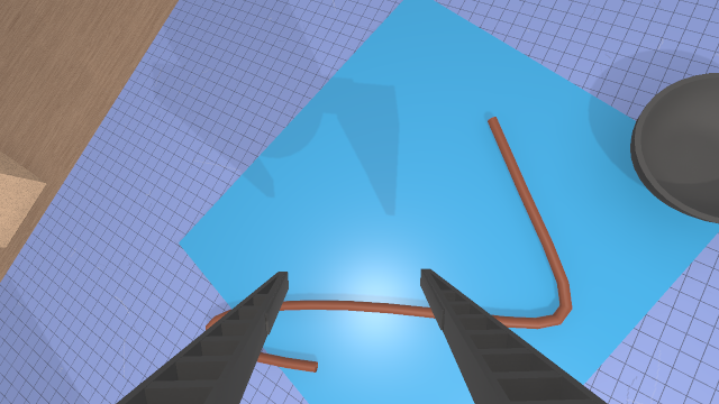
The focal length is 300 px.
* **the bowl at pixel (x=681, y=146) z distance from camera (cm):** 19
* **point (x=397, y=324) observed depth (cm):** 20
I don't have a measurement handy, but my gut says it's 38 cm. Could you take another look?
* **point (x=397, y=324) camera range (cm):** 20
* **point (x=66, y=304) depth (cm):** 25
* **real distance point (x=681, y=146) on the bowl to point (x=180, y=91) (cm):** 37
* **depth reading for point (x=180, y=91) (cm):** 27
